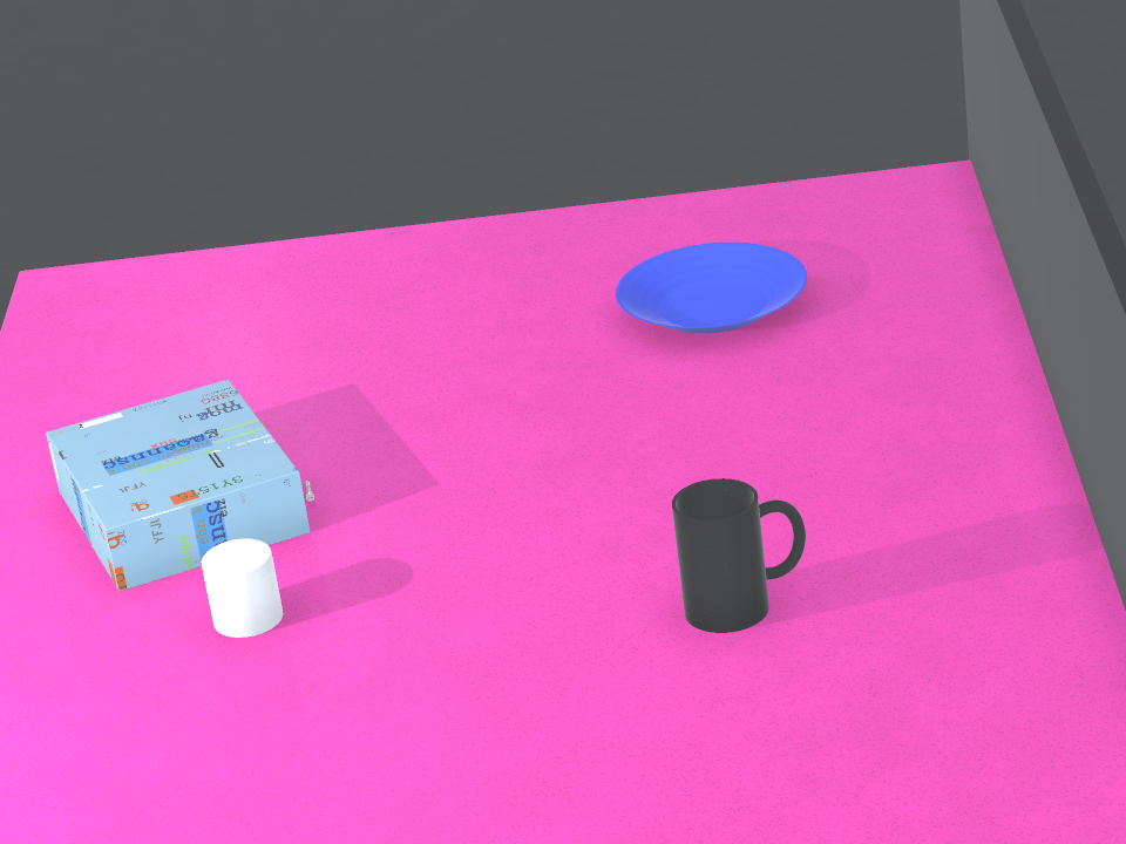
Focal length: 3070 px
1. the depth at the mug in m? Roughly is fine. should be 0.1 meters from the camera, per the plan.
2.4 meters
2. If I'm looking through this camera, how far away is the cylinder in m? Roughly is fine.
2.5 meters
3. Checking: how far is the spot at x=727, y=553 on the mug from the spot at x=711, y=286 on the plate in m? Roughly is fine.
0.6 meters
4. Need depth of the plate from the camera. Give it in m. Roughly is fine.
3 meters
